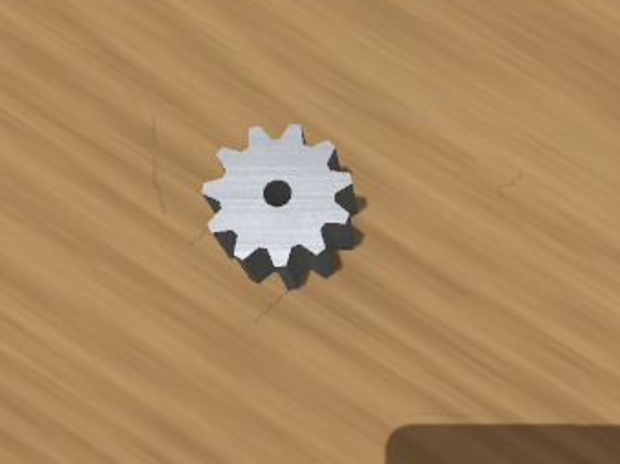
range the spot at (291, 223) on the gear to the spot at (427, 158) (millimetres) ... 40
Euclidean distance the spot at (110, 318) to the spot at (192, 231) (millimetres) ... 25
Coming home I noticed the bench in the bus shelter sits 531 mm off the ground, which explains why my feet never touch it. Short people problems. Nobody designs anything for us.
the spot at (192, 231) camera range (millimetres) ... 250
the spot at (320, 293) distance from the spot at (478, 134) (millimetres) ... 49
